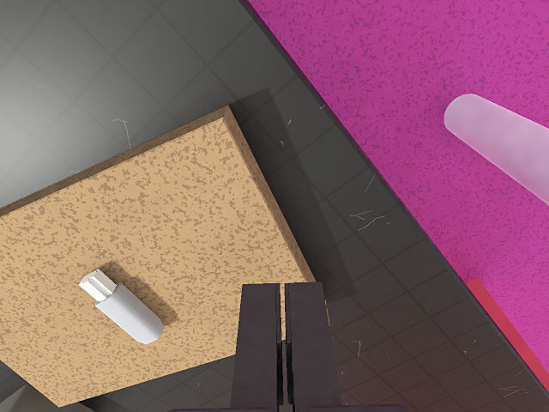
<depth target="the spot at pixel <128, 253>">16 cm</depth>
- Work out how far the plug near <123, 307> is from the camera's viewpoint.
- 16.2 cm.
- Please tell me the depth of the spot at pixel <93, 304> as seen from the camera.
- 17.5 cm.
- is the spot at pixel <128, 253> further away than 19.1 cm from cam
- No.
